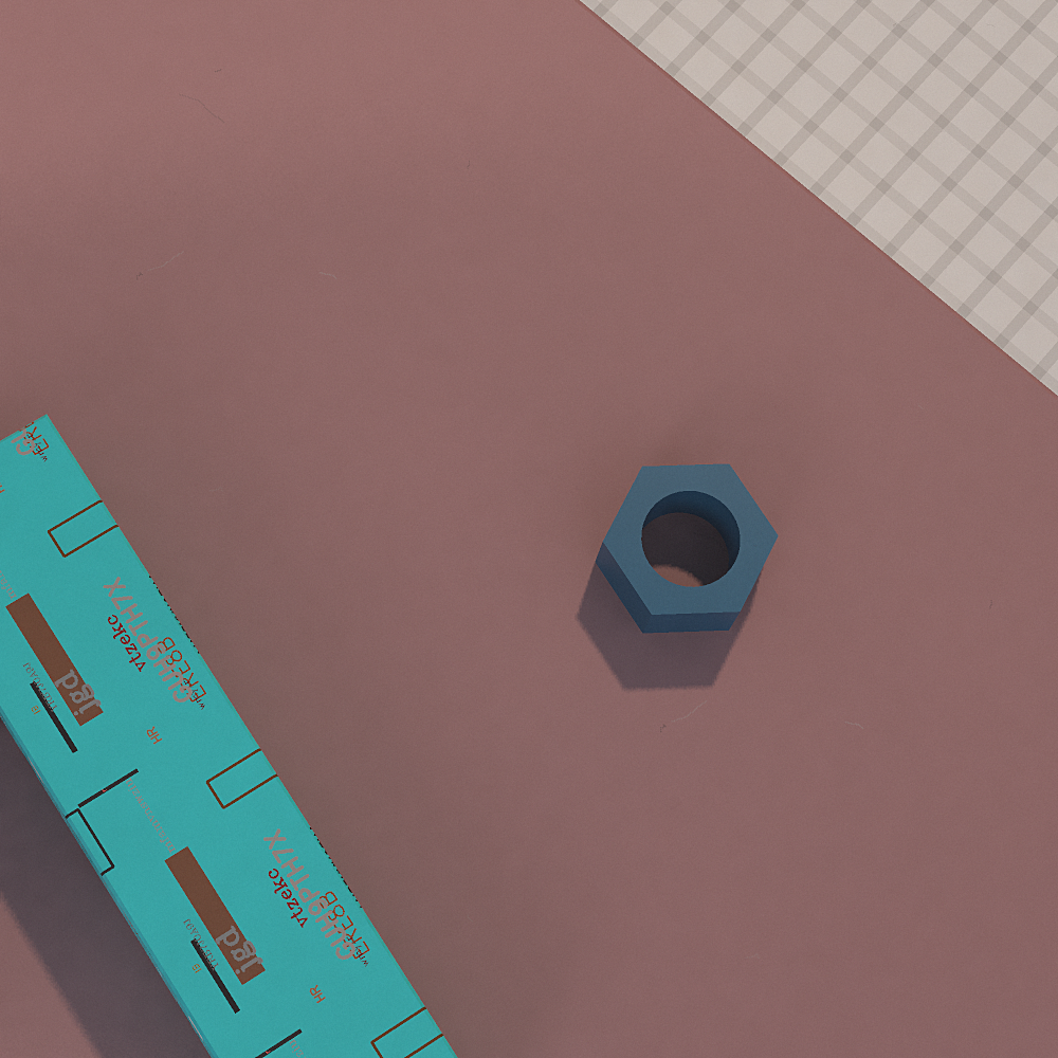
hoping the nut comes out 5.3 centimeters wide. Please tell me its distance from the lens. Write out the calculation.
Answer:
Actual span ≈ 3.8 cm
Opposite edges: (617, 514), (753, 582)
Apparent span = √((753 - 617)² + (582 - 514)²) = 152 px
Focal length ≈ 2870 px
Depth = focal length × actual span / apparent span = 2870 × 3.8 / 152 = 71.8 cm
